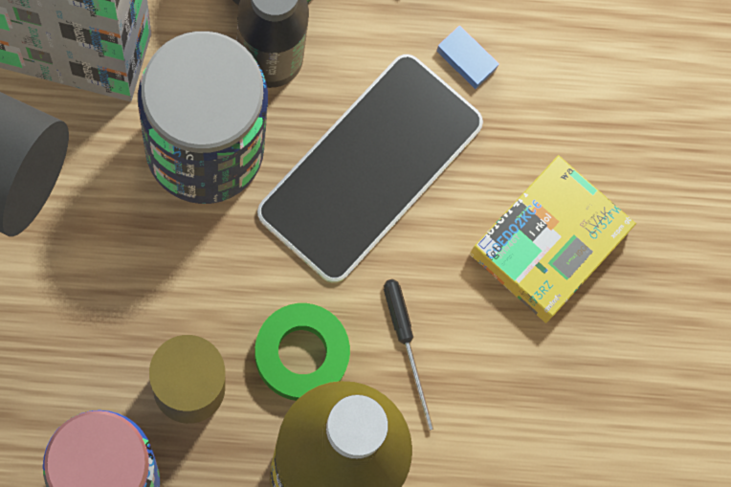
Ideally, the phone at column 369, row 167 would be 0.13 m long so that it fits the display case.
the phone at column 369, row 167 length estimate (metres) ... 0.16
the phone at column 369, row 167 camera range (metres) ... 1.33
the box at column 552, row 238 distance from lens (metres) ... 1.3
